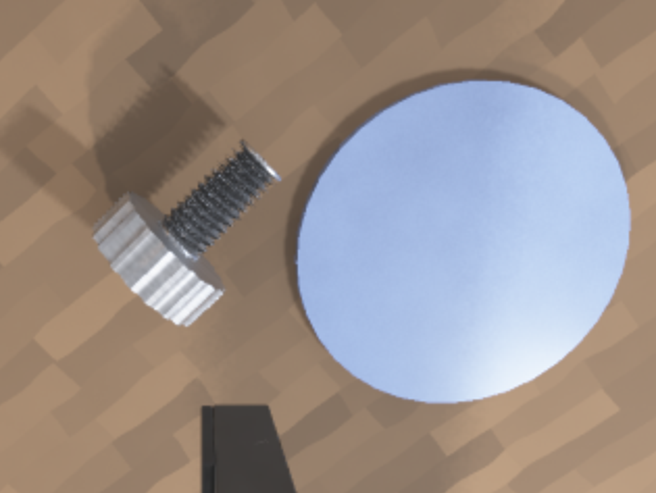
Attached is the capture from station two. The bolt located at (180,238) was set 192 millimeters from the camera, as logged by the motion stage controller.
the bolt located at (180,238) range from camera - 192 millimeters
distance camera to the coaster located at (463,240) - 233 millimeters
